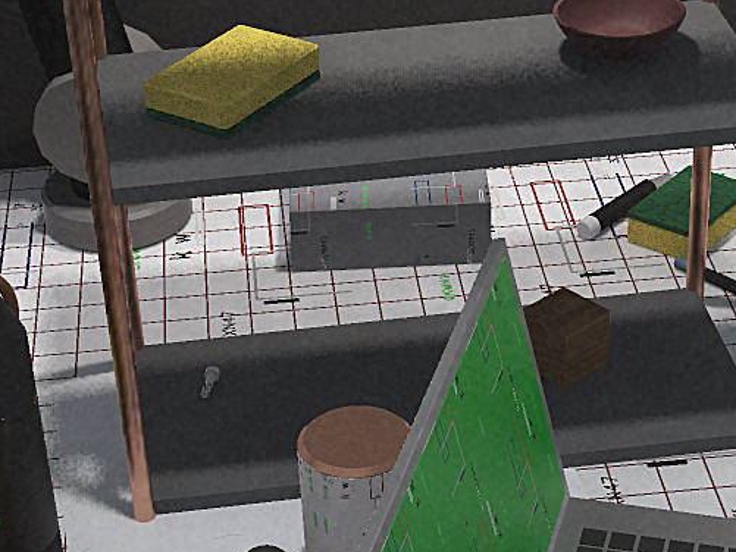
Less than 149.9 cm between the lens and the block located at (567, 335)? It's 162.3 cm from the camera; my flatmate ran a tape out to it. no
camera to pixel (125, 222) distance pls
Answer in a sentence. The depth is 166.1 cm.
